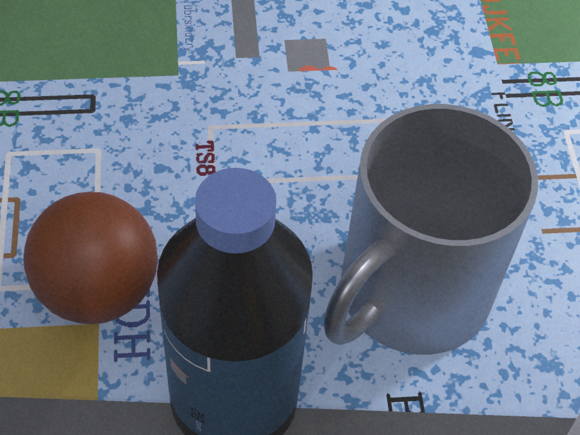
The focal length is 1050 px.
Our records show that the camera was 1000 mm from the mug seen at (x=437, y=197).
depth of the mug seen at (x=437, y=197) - 1000 mm
